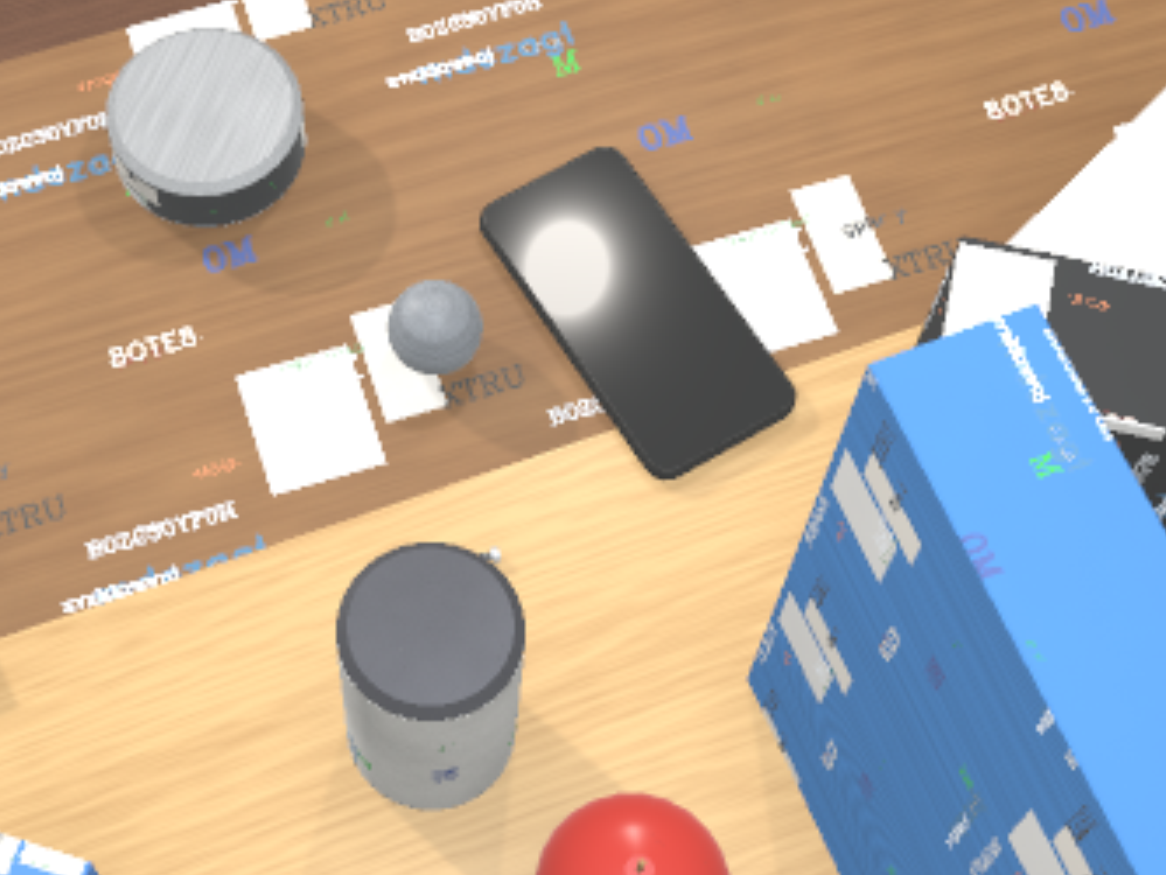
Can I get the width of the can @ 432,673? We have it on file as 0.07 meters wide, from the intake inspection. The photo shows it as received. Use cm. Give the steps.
True span = 7.0 cm, as given
So the width is 7.0 cm.
